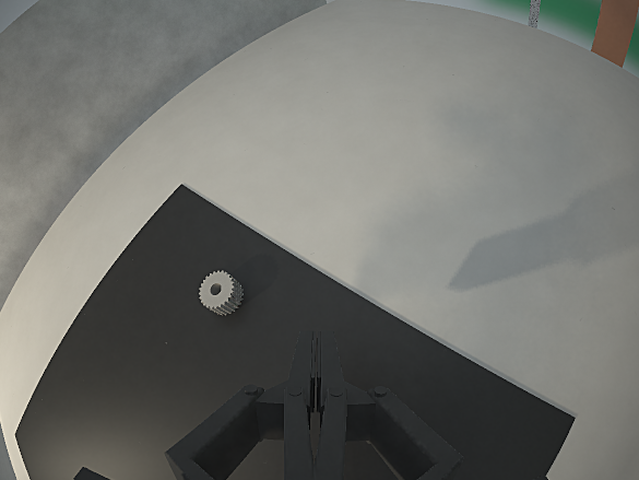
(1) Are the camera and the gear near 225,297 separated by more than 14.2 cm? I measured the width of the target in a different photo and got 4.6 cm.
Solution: Yes.
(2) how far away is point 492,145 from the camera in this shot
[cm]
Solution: 24.5 cm.
